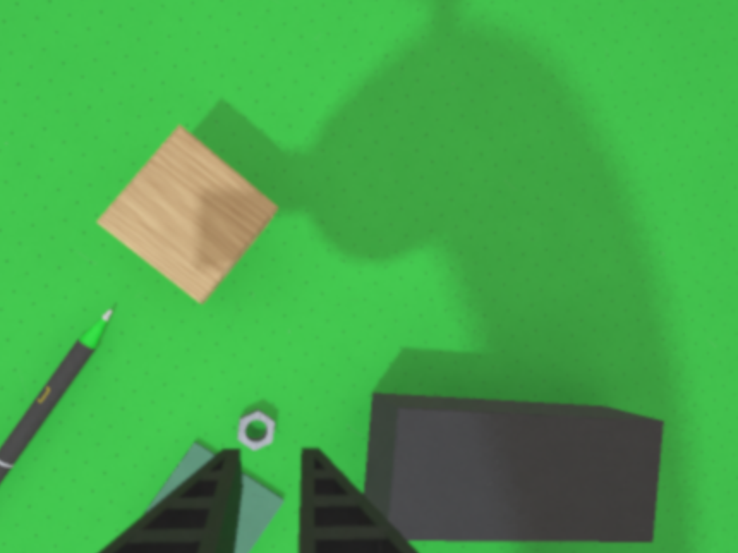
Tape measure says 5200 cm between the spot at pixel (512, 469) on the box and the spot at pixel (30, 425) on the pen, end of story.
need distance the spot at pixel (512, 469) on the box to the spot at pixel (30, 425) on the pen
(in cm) I think there's been a mix-up: it looks like 21.3 cm, not 5200 cm.
